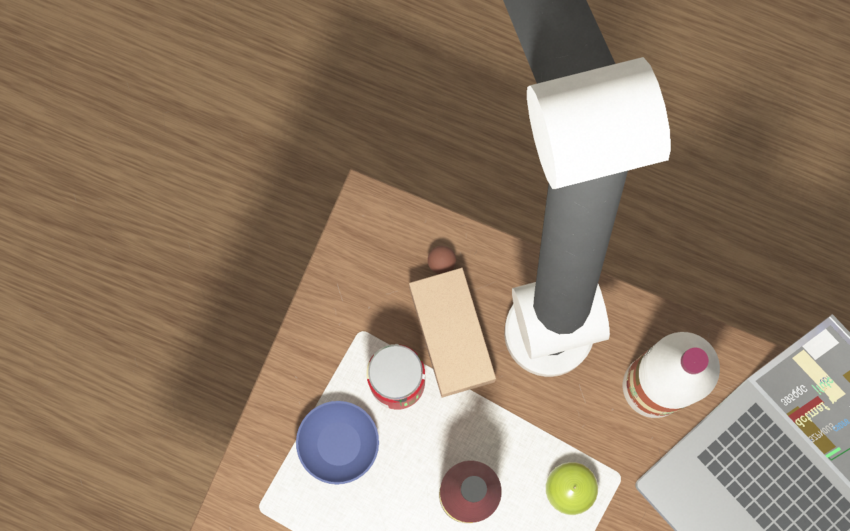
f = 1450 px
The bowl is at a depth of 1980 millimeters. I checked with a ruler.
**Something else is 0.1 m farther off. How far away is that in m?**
2.08 m.

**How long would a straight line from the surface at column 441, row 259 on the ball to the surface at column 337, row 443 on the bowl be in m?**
0.29 m.

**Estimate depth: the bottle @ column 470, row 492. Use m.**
1.67 m.

